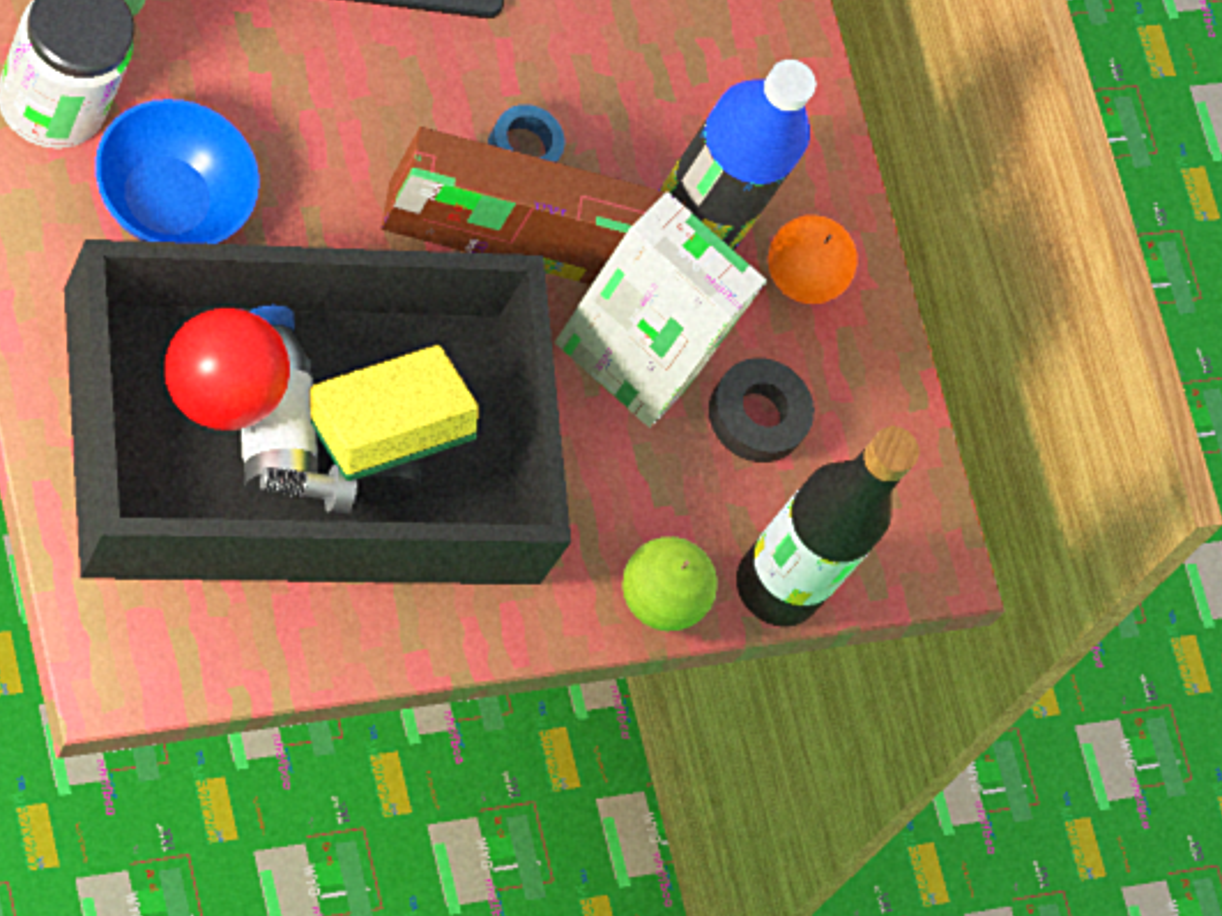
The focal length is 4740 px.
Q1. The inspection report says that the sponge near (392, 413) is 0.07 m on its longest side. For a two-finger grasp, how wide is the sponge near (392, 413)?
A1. Roughly 0.05 m.

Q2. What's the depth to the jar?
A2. Roughly 2.18 m.

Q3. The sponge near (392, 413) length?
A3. 0.07 m.

